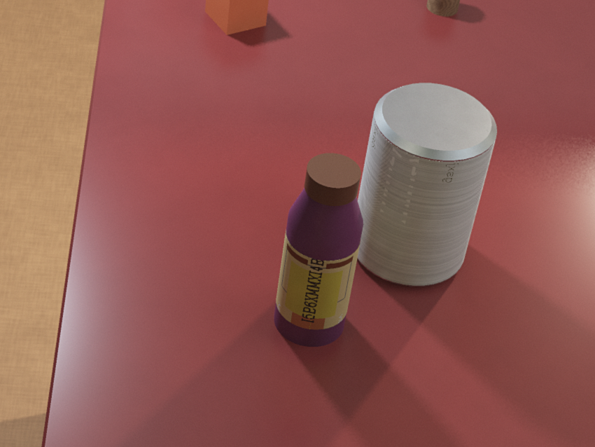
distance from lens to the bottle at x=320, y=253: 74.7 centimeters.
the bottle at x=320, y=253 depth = 74.7 centimeters.
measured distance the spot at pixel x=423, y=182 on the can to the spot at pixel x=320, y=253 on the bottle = 8.2 centimeters.
